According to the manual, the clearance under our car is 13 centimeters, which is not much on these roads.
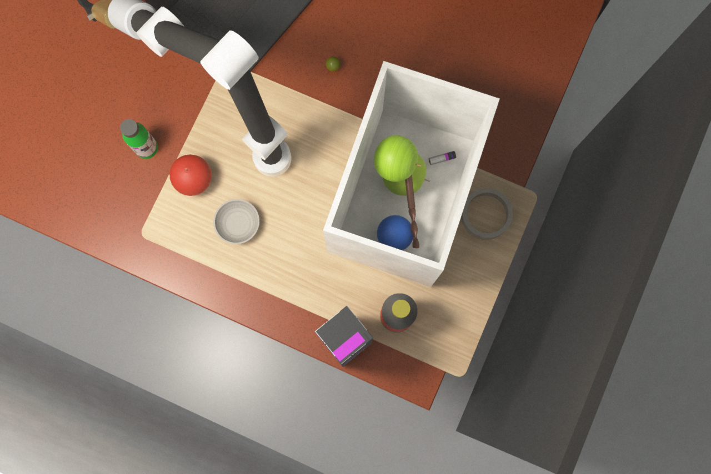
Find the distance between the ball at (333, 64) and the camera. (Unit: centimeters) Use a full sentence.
The ball at (333, 64) has a depth from the camera of 158.1 centimetres.
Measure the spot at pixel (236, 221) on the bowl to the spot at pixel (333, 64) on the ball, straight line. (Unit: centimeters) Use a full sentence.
The segment joining the spot at pixel (236, 221) on the bowl and the spot at pixel (333, 64) on the ball has a length of 35 centimetres.
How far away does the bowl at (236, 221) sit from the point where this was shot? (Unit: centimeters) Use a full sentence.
The distance from the camera to the bowl at (236, 221) is 154.8 centimetres.
